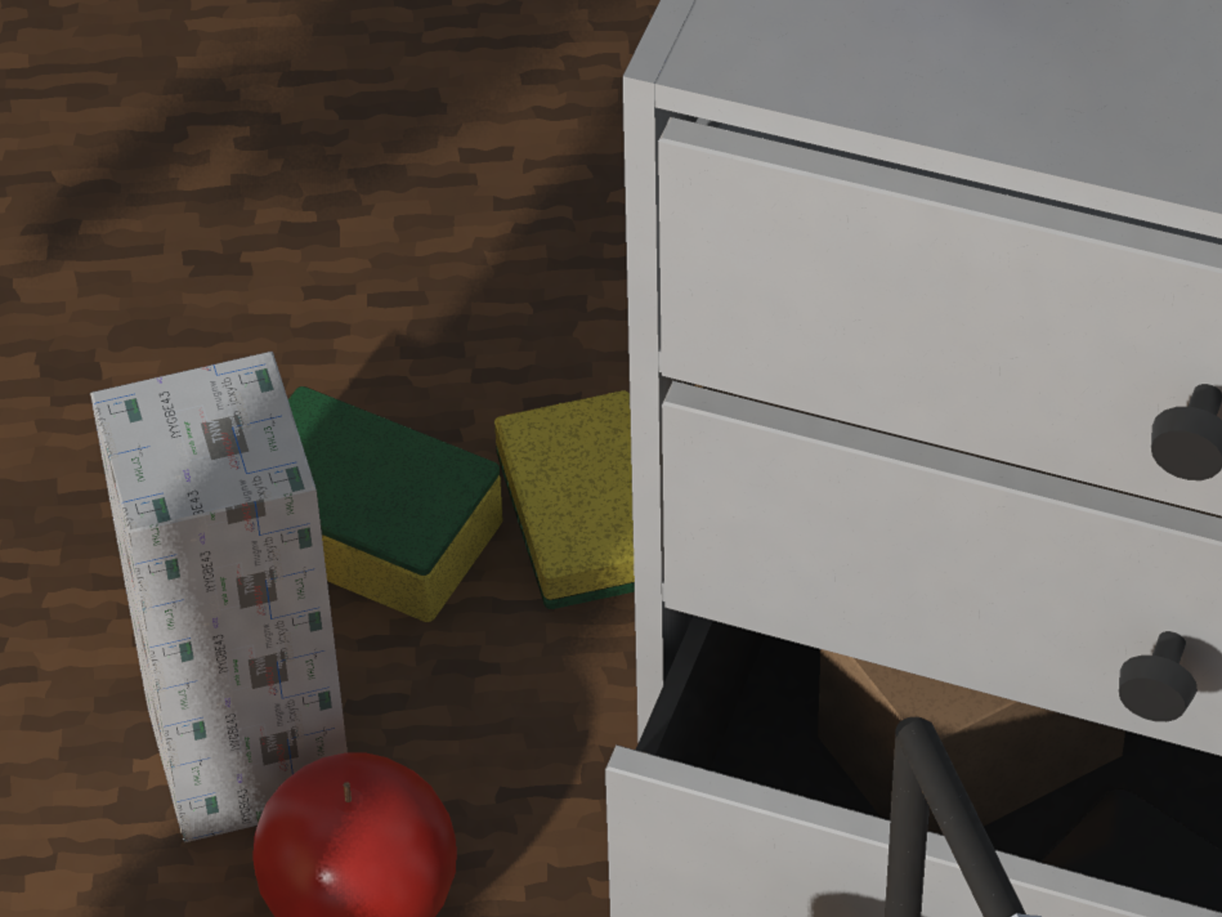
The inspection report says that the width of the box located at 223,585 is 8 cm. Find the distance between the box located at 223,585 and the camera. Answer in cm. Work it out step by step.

True size ≈ 8.0 cm (from the question)
Endpoints: (132, 614), (325, 579)
Size in the image = √((325 - 132)² + (614 - 579)²) = 196 px
Focal length ≈ 4020 px
Depth = focal length · true size / size in the image = 4020 · 8.0 / 196 = 164.1 cm
